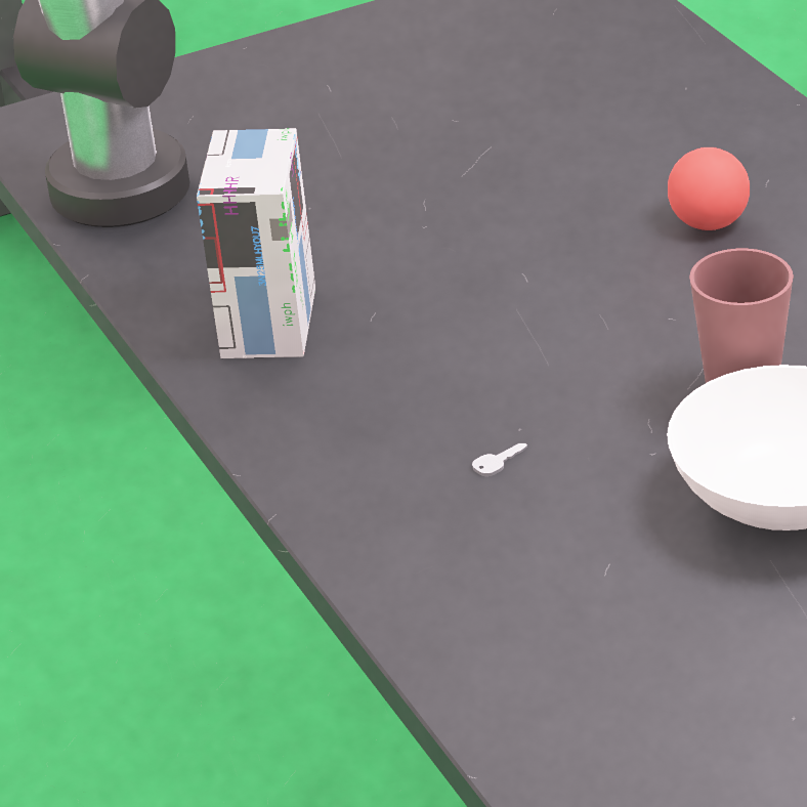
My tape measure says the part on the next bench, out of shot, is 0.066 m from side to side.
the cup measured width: 0.07 m
